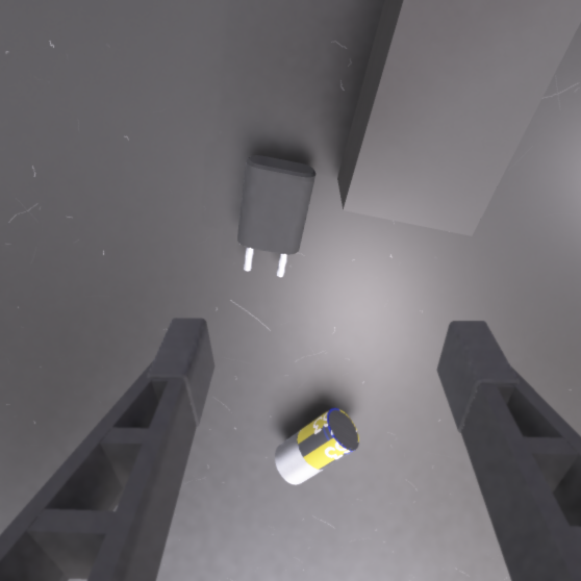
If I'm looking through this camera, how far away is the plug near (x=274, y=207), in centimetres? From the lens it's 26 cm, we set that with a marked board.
26 centimetres.

